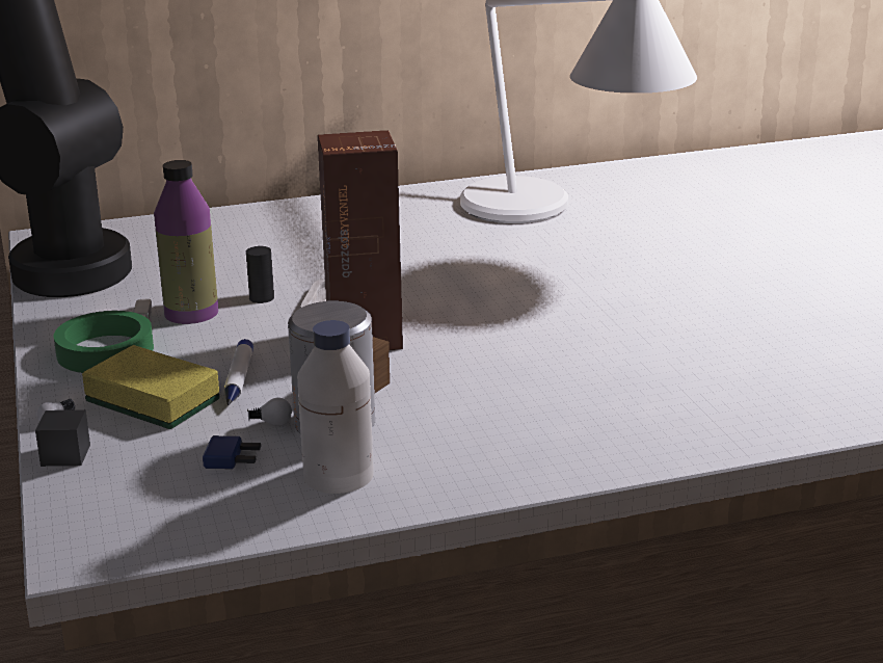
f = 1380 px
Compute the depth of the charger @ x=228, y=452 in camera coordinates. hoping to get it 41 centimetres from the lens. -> 119.5 centimetres
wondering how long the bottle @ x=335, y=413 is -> 14.7 centimetres
